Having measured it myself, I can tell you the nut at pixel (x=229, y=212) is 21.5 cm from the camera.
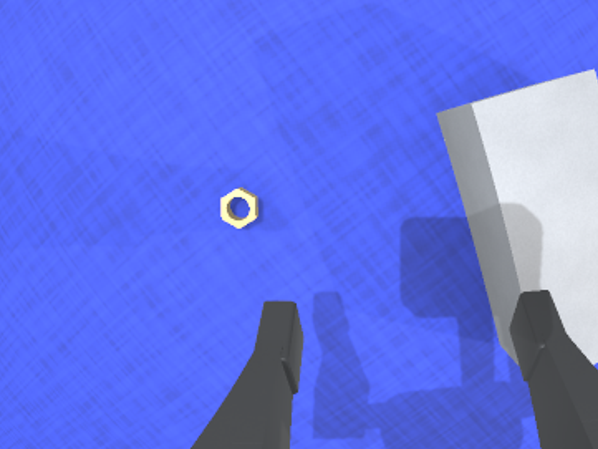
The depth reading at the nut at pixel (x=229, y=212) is 21.5 cm.
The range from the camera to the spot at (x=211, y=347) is 23.5 cm.
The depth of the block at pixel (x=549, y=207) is 15.7 cm.
